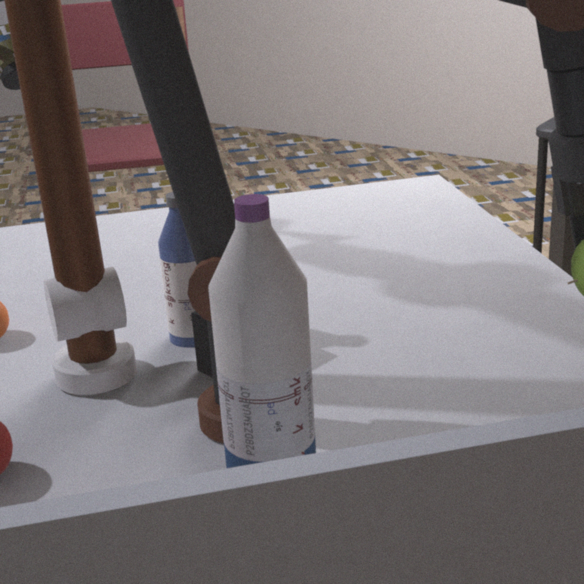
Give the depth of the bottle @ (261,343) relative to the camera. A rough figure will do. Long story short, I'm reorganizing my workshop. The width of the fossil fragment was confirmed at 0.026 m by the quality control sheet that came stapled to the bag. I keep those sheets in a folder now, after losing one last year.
About 0.8 m.
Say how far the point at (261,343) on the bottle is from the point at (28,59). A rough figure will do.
About 0.44 m.
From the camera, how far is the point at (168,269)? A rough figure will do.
About 1.19 m.
